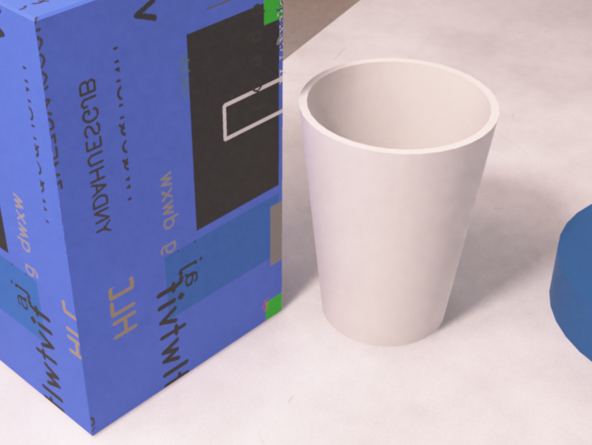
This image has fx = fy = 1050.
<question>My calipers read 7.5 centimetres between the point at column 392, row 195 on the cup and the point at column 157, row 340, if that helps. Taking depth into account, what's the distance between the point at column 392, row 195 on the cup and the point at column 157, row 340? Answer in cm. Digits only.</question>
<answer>7.5</answer>
